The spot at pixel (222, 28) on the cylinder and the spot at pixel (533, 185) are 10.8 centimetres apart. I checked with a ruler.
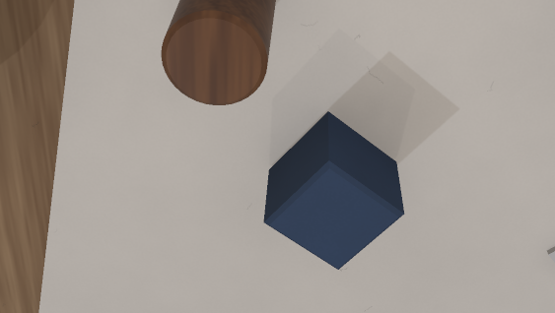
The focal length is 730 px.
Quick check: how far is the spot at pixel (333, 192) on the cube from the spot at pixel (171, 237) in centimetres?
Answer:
~6.4cm
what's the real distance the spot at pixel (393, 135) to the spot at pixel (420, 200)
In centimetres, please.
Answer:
~2.4cm
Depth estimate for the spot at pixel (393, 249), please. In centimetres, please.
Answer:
~21.4cm
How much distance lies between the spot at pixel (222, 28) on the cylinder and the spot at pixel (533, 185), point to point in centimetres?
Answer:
10.8cm
